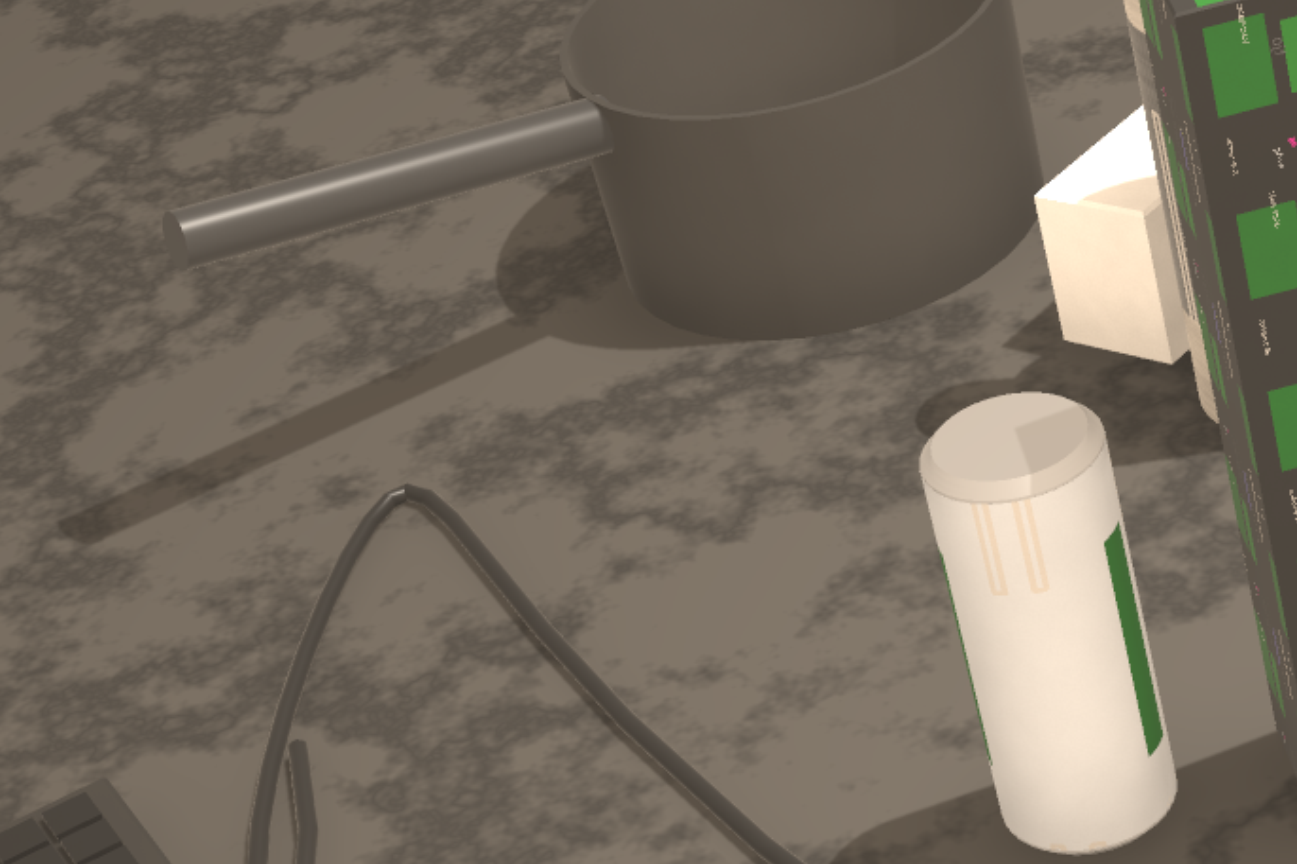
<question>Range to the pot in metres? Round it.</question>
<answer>About 1.42 m</answer>
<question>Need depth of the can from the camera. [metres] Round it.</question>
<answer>About 1.11 m</answer>
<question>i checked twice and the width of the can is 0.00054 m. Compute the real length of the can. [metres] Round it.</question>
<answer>About 0.14 m</answer>
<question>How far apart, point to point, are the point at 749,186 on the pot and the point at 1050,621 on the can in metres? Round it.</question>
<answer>About 0.35 m</answer>
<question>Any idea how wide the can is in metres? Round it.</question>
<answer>0.00054 m can't be right. It looks like about 0.05 m.</answer>
